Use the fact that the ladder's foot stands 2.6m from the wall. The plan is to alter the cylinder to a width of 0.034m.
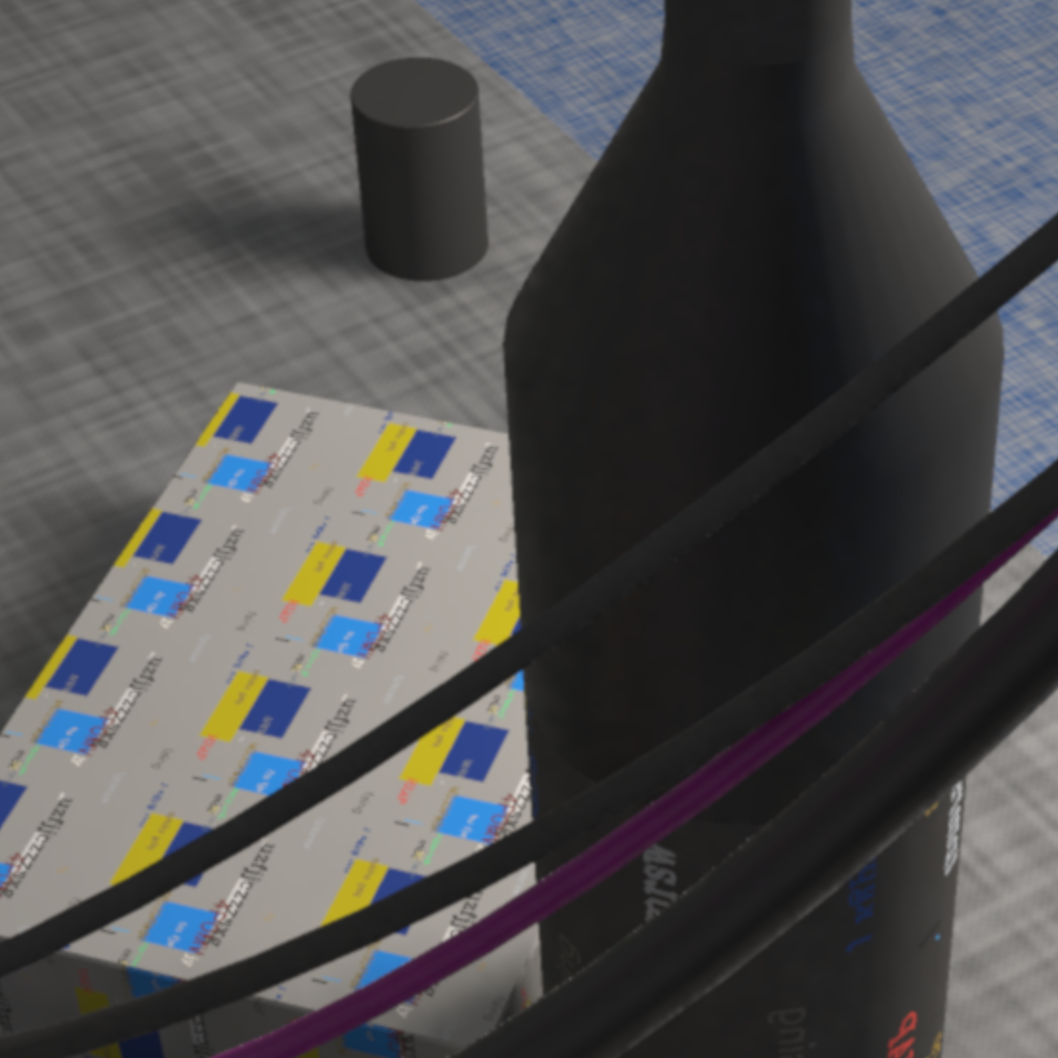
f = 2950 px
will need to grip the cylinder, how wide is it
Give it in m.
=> 0.038
